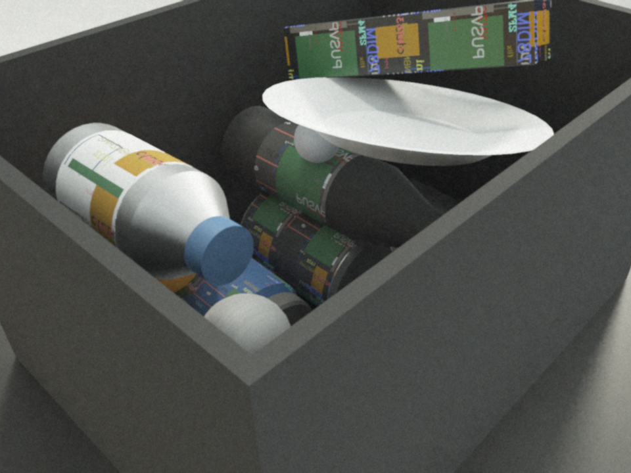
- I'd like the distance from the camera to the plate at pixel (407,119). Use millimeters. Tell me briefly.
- 460 mm, roughly.
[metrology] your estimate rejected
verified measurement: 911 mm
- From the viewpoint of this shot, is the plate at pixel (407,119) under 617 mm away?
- No.
